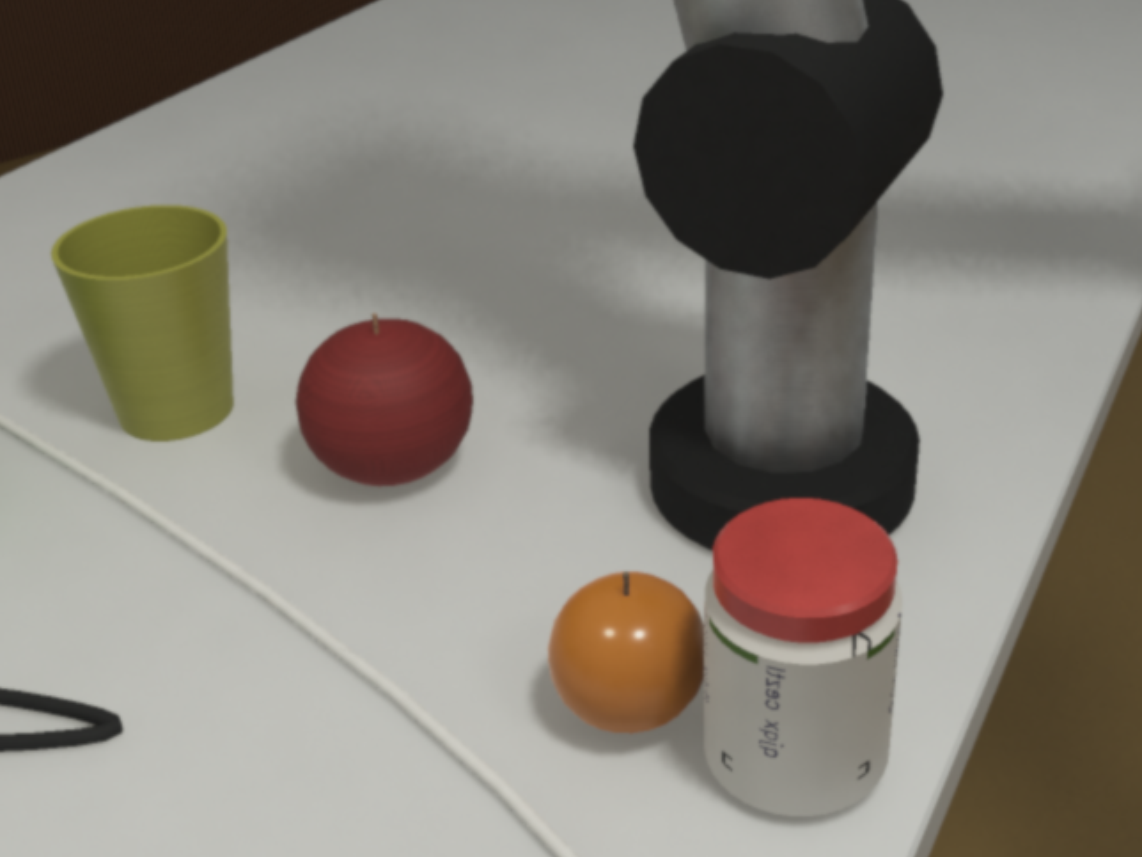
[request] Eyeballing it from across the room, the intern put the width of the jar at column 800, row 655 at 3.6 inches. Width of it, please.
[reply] 2.7 inches
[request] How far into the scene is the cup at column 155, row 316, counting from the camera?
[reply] 27.6 inches
